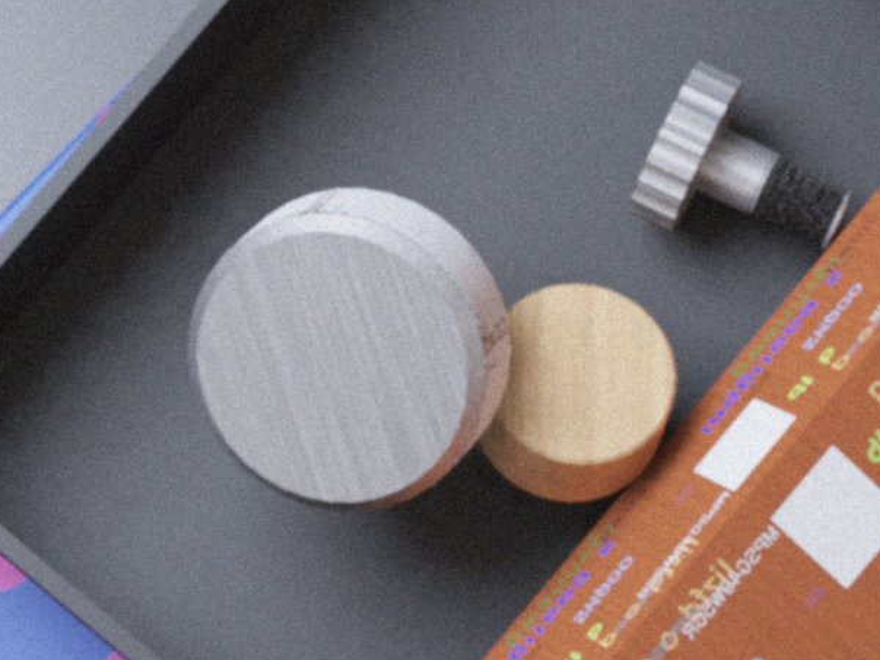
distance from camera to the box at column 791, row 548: 154 centimeters.
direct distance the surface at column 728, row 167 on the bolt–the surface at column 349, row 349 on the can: 14 centimeters.
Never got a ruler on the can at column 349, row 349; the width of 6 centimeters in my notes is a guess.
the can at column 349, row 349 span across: 9 centimeters.
